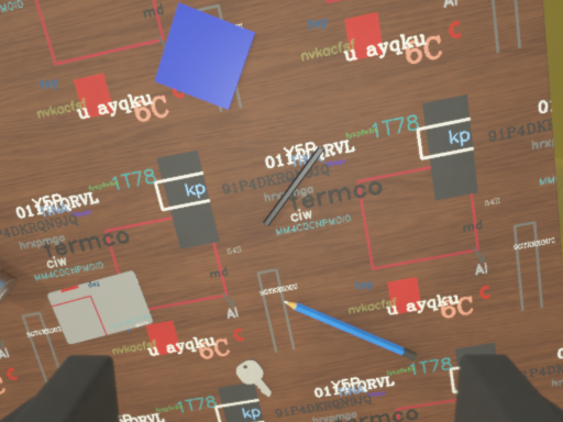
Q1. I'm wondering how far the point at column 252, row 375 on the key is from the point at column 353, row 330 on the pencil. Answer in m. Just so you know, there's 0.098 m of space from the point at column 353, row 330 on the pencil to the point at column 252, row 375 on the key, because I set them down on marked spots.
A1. 0.098

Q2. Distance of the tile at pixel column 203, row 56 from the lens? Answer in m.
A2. 0.318

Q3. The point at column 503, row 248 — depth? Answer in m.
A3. 0.354

